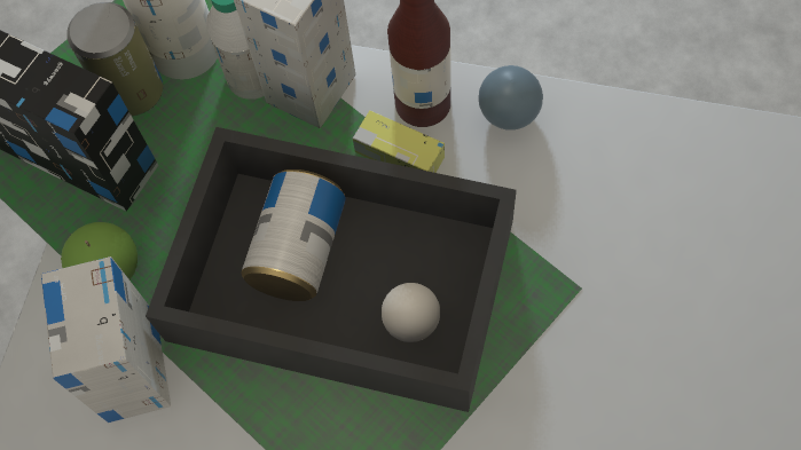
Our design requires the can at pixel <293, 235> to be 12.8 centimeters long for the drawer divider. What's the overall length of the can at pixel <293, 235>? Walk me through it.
Depth ≈ 103.3 cm
Endpoints: (274, 295), (315, 172)
Apparent span = √((315 - 274)² + (295 - 172)²) = 130 px
Focal length ≈ 1080 px
True span = depth · apparent span / focal length = 103.3 · 130 / 1080 = 12.4 cm
